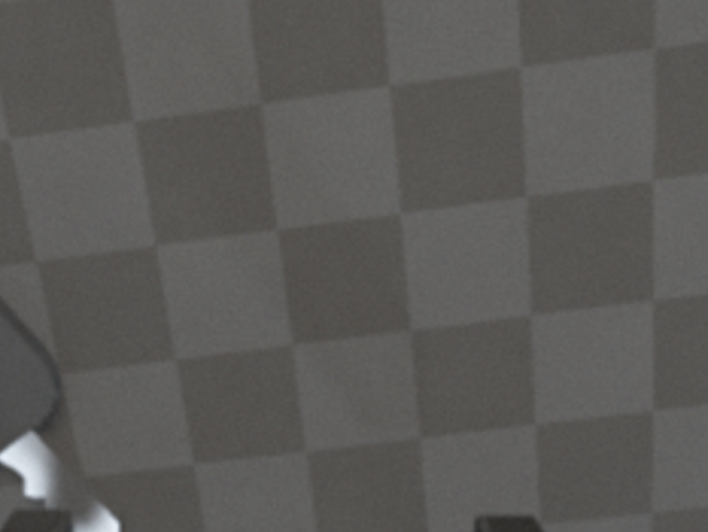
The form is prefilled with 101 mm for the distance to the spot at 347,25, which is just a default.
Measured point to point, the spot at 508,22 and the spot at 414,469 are 58 mm apart.
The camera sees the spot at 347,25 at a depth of 102 mm.
